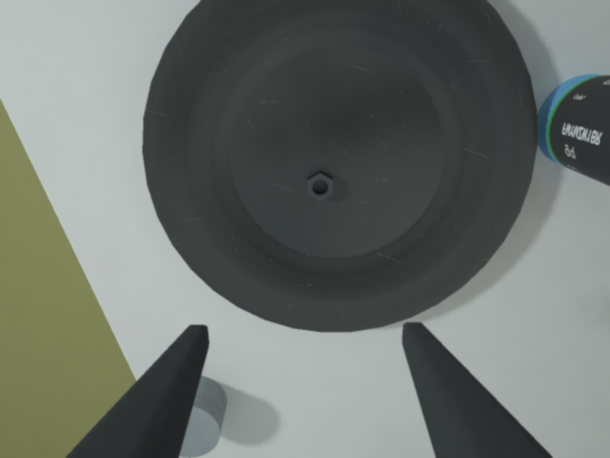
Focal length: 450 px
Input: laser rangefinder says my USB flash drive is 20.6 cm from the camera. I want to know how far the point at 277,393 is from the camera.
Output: 36 cm
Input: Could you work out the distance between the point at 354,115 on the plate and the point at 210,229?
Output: 11.7 cm
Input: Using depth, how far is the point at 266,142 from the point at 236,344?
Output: 15.6 cm
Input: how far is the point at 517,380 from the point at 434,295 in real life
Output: 11.8 cm
